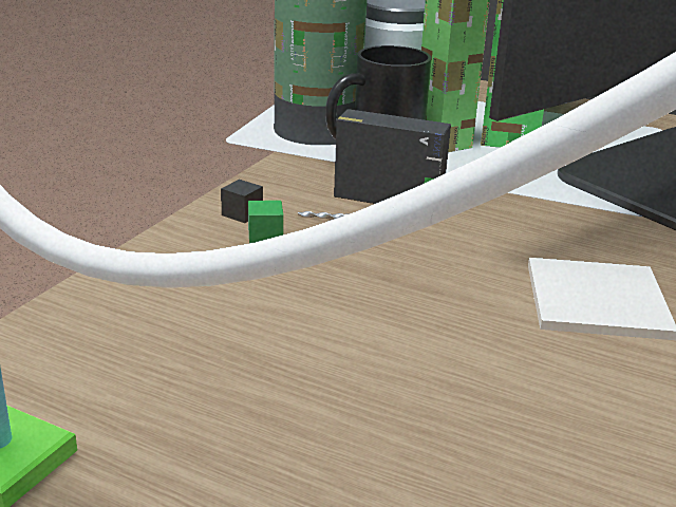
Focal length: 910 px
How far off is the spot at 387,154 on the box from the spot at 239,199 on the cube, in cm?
12.8 centimeters
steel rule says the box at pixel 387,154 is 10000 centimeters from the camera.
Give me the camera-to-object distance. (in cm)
It looks closer to 75 centimeters, so I'd double-check that 10000 centimeters.
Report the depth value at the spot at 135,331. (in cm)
58.7 centimeters
